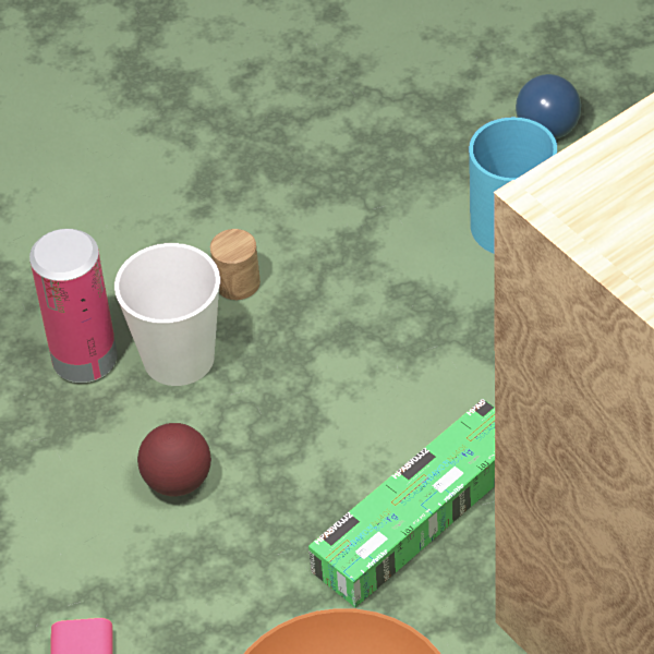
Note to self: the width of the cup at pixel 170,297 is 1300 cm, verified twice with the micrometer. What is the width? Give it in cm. 1300 cm can't be right. It looks like about 7 cm.
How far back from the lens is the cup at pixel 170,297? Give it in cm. 205 cm
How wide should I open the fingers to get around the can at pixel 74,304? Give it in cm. 5 cm
